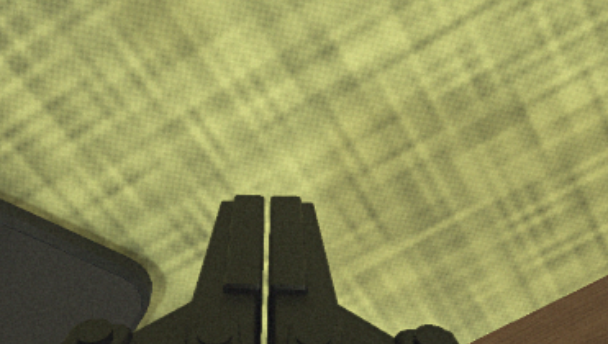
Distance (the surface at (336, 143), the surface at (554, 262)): 7.3 cm
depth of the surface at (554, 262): 18 cm
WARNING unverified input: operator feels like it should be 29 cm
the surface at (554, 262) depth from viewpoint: 18 cm
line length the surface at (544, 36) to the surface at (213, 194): 8.8 cm
